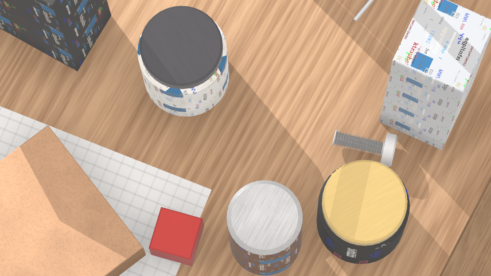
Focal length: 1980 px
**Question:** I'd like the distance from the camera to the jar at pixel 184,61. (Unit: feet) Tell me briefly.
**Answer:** Somewhere near 5.7 ft.

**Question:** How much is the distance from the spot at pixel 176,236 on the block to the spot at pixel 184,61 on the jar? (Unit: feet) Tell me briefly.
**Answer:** Around 0.5 ft, point to point.

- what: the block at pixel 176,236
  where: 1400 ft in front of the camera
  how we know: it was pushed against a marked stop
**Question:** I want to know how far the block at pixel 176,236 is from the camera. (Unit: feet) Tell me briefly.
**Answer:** About 5.9 ft, going by the photo. Is 1400 ft a typo?

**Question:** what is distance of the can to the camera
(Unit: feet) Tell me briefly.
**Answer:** Roughly 5.6 ft.

